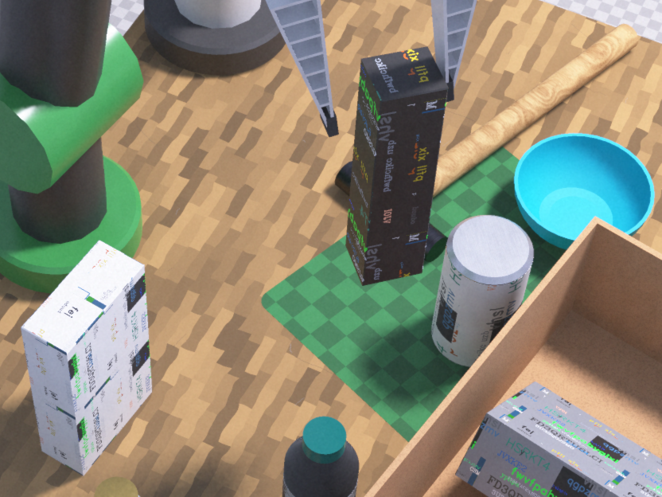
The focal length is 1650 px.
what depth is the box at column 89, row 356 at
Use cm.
116 cm
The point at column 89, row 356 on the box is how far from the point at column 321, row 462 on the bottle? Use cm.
18 cm
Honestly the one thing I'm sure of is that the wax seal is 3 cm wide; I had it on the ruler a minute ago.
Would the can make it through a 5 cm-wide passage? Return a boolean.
false
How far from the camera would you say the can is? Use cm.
123 cm
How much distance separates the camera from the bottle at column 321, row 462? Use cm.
113 cm
